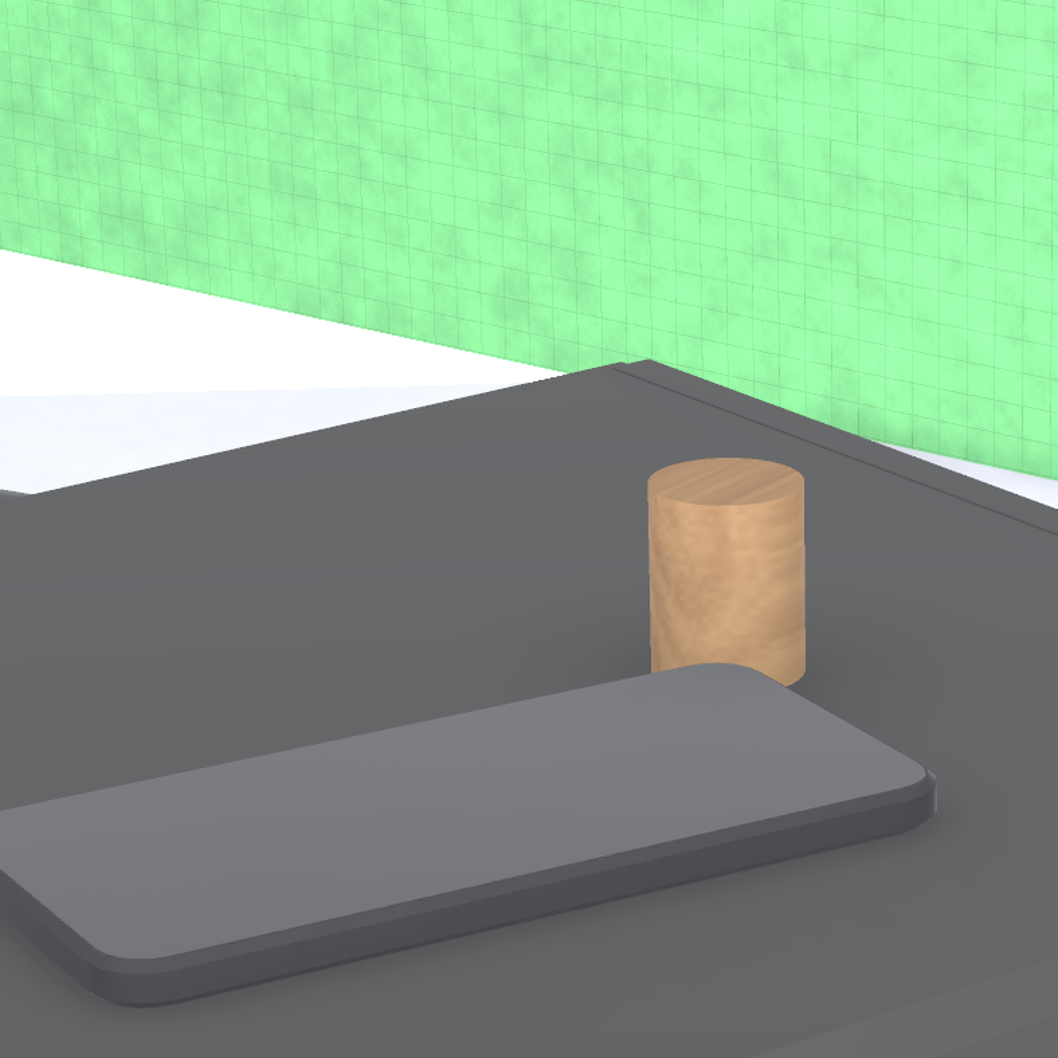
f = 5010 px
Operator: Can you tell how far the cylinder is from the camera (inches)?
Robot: I'd say 35.9 inches.
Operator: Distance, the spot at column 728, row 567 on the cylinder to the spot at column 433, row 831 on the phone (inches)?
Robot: Just about 4 inches.
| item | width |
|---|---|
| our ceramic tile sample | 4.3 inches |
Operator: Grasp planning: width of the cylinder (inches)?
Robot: I'd estimate 1.1 inches.
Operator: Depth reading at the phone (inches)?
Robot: Depth: 32.9 inches.
